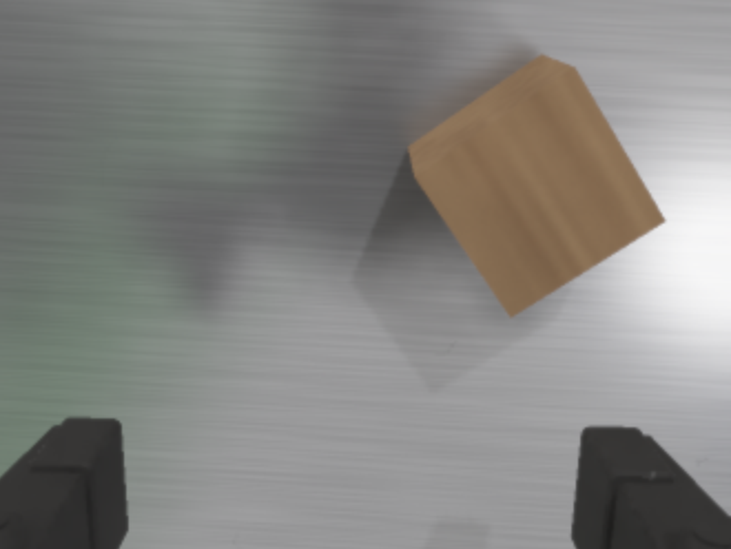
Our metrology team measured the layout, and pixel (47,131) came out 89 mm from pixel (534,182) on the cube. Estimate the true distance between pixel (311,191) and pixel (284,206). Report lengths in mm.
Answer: 6 mm.
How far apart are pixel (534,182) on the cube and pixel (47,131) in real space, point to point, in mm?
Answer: 89 mm.
